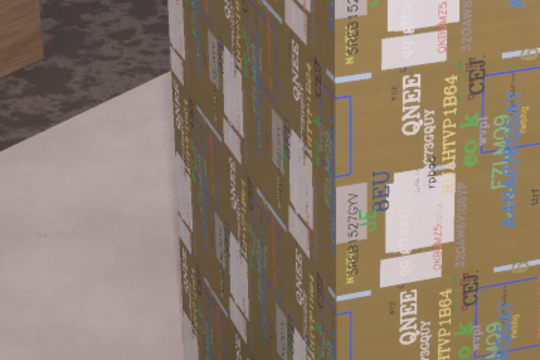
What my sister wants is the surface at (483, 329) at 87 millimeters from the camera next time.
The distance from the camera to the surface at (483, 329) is 542 millimeters.
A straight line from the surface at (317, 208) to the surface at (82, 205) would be 342 millimeters long.
